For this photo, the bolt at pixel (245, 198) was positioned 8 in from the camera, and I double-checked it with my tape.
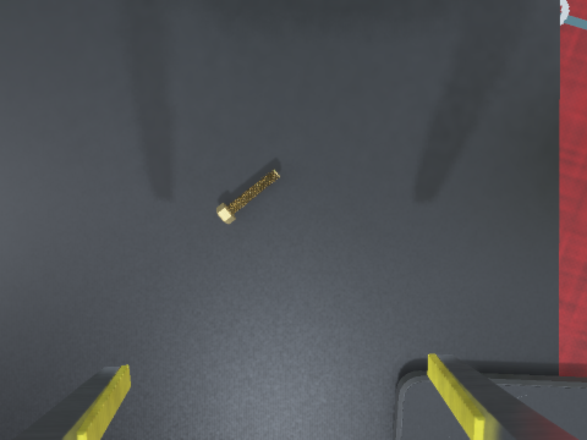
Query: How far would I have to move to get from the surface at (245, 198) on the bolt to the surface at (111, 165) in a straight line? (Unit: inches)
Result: 2.6 in.
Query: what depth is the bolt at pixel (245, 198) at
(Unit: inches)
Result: 8 in.
